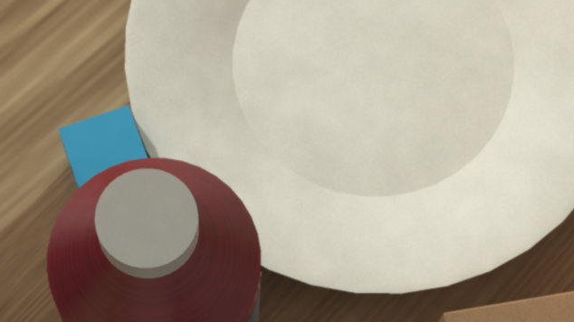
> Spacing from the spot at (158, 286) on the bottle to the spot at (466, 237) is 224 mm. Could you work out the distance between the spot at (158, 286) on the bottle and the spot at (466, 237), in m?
0.224 m.
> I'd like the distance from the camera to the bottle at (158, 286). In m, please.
About 0.67 m.
